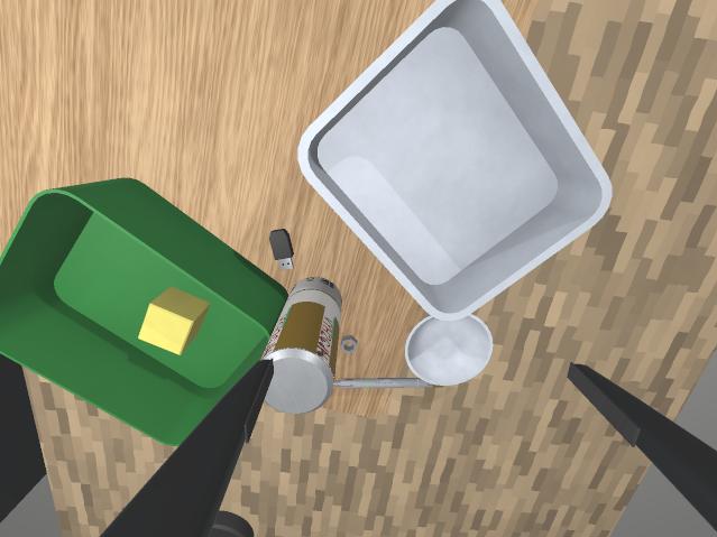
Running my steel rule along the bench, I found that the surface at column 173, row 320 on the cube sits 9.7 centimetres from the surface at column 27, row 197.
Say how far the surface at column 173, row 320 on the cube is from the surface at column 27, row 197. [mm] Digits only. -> 97
